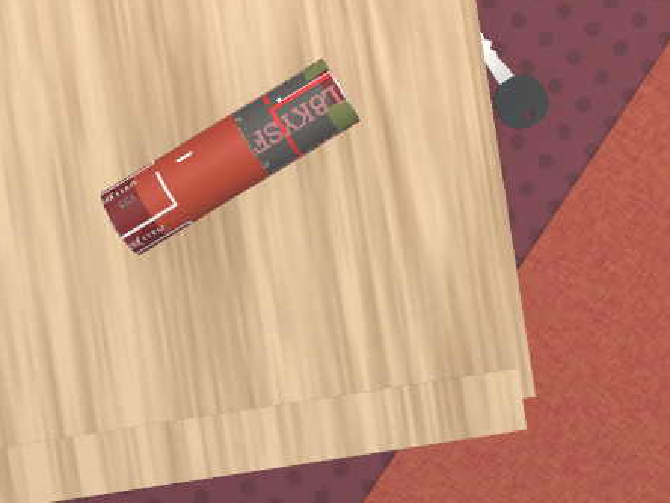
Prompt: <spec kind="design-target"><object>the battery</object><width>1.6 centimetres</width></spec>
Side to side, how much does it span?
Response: about 1.8 centimetres

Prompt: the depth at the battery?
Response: about 35.8 centimetres

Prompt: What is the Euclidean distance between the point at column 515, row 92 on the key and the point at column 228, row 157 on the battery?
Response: about 36.2 centimetres

